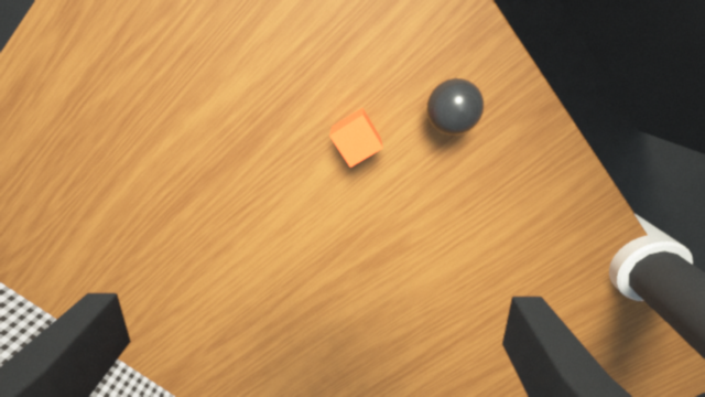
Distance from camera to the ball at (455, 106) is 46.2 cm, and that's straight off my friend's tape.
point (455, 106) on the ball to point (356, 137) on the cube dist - 13.3 cm
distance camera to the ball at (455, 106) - 46.2 cm
